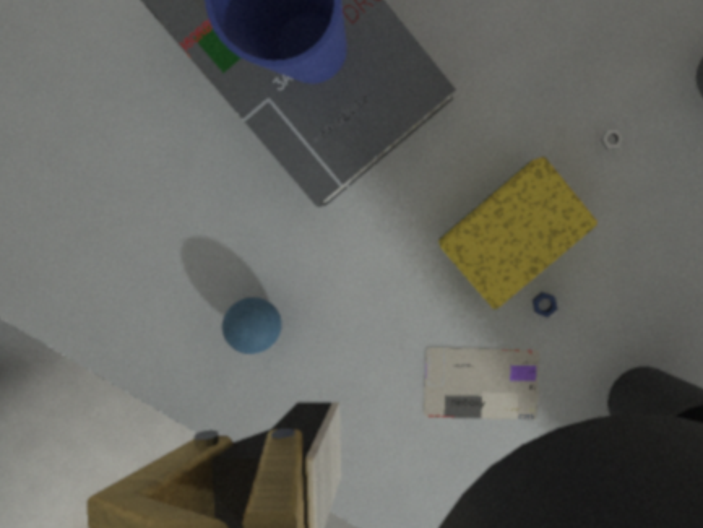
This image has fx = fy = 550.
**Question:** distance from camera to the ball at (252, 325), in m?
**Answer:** 0.387

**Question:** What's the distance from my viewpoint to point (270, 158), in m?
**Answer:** 0.411

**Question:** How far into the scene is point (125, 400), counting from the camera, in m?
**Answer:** 1.296

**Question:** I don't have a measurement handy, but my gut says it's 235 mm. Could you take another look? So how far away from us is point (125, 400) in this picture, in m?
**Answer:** 1.296

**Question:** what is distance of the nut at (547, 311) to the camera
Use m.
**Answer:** 0.39

